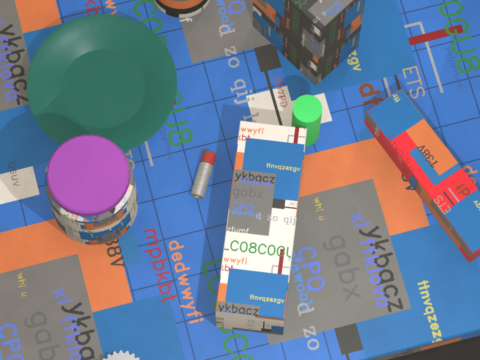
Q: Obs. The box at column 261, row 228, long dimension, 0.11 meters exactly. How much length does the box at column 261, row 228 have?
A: 0.11 meters end to end.
